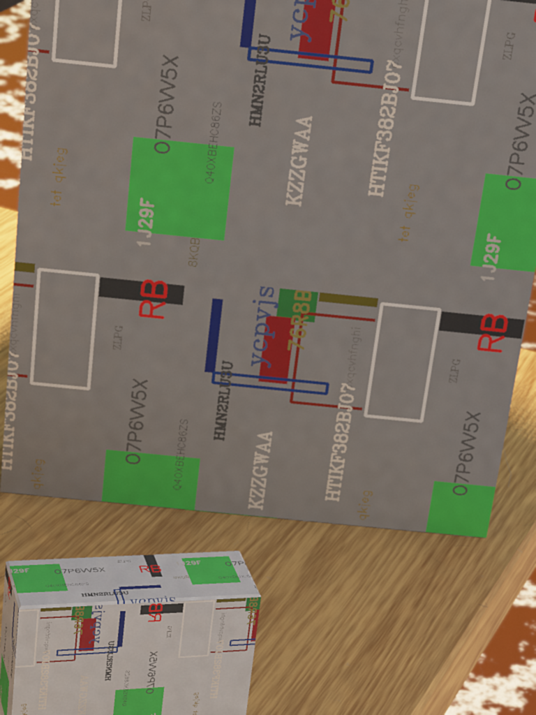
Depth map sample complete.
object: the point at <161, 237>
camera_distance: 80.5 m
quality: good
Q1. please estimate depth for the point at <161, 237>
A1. 80.5 m can't be right. It looks like about 80.5cm.

